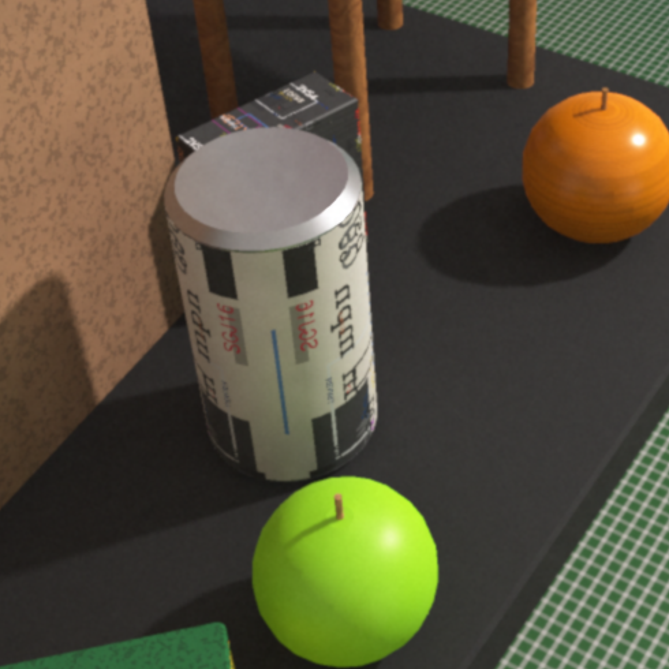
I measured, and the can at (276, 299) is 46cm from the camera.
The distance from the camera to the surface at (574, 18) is 248.2cm.
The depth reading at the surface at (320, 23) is 79cm.
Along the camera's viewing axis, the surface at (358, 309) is 48.9cm out.
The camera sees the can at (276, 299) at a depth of 46cm.
